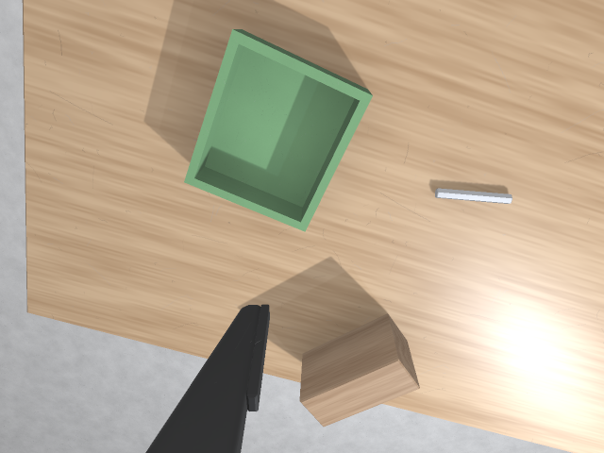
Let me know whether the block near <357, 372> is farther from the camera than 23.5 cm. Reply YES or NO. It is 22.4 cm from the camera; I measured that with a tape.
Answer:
NO
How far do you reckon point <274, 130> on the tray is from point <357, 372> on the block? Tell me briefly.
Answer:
14 cm
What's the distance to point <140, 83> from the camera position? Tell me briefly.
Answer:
The camera is 19.5 cm from point <140, 83>.
